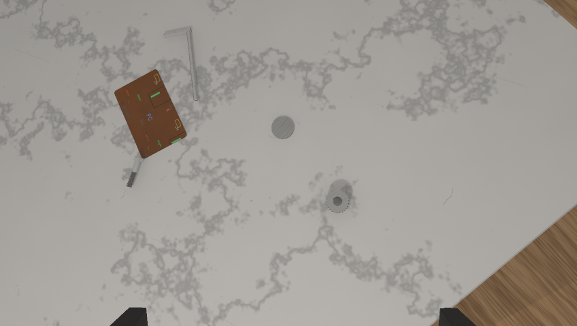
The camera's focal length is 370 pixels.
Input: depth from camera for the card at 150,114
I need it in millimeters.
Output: 391
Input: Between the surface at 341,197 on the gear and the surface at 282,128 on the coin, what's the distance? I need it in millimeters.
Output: 92
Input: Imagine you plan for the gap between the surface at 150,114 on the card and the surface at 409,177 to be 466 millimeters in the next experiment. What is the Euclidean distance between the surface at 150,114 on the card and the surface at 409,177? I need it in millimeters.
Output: 274
